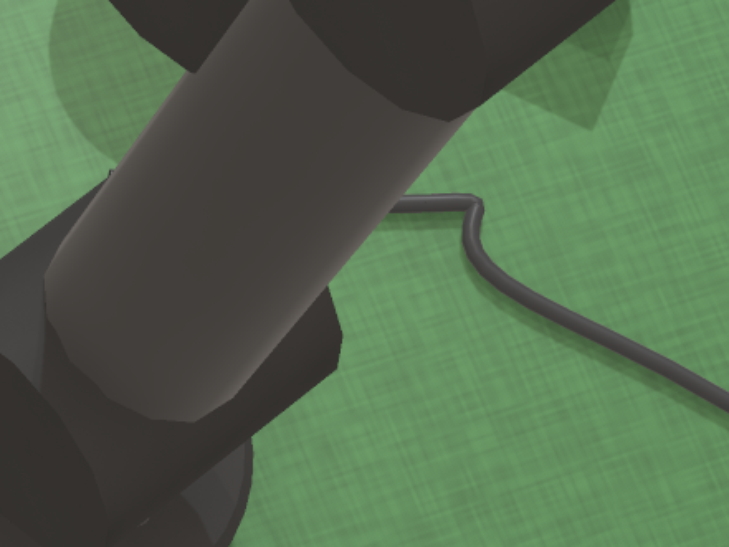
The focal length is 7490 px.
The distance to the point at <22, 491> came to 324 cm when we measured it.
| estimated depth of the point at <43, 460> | 320 cm |
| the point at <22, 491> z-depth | 324 cm |
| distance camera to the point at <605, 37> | 354 cm |
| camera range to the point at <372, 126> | 285 cm |
